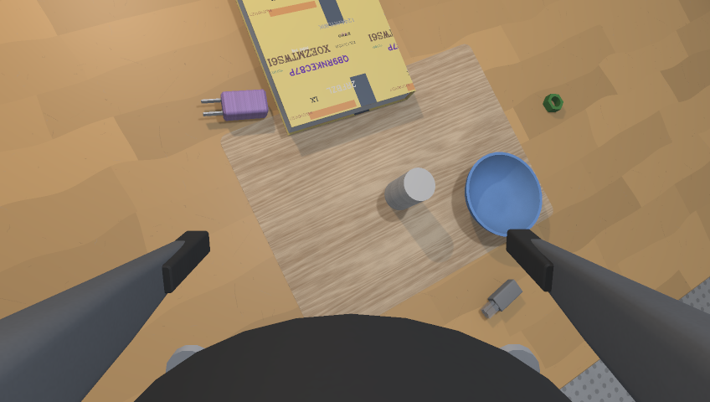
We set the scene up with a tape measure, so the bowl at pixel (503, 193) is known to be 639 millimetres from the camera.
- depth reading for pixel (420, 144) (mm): 623
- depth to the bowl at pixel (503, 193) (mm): 639
